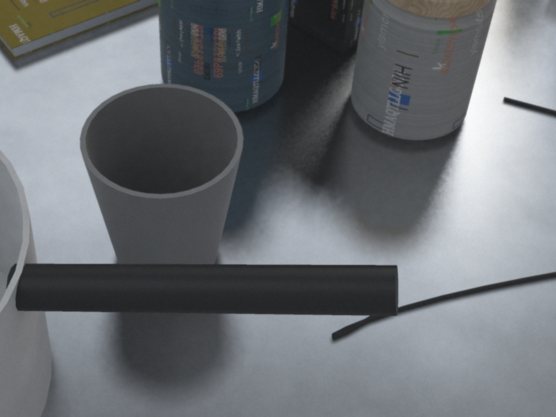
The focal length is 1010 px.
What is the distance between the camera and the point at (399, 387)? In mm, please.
About 553 mm.
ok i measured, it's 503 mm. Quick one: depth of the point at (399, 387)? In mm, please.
Using the given value, 503 mm.
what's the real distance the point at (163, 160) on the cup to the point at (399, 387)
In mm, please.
It comes to 173 mm.
